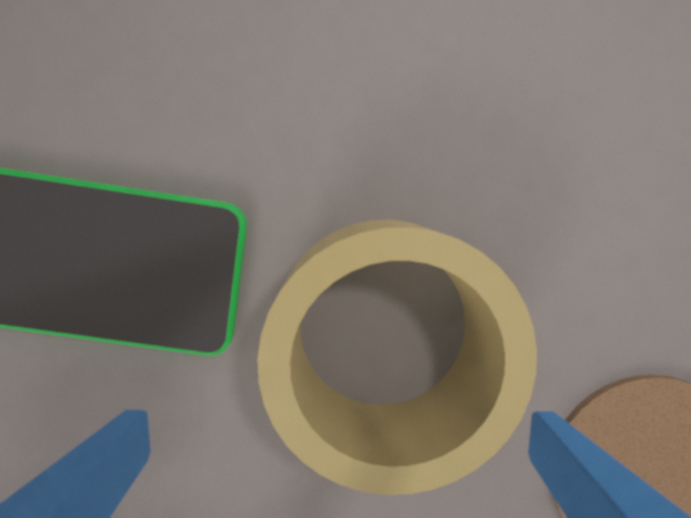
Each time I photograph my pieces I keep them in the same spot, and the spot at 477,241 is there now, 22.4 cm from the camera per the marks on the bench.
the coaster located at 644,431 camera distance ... 23.7 cm
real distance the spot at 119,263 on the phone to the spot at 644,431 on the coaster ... 28.5 cm
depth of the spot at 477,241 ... 22.4 cm
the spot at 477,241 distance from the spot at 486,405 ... 8.1 cm
